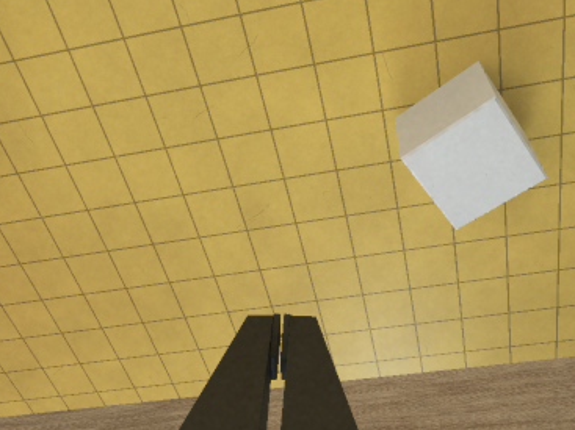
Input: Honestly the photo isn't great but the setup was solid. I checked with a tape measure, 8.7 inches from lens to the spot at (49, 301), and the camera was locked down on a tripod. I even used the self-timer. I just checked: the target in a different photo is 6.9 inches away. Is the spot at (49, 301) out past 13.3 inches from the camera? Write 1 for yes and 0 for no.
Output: 0
